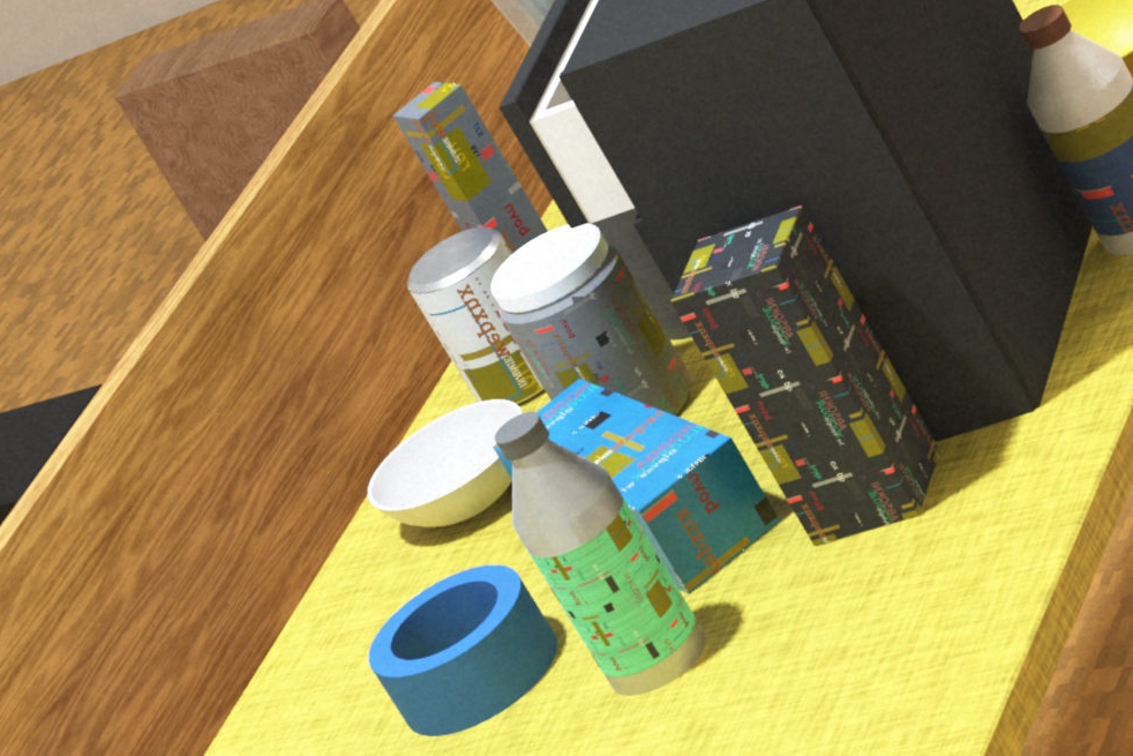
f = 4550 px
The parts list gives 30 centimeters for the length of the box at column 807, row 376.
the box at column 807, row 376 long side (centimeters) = 30
